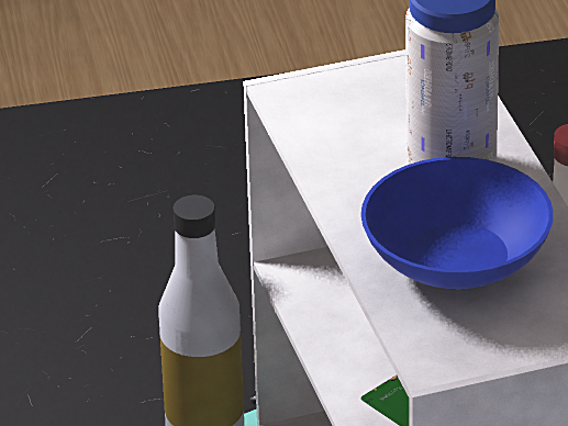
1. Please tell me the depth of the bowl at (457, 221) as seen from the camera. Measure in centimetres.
Approximately 237 cm.
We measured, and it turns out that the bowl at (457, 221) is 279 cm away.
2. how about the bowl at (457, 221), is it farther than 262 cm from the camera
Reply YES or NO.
YES.
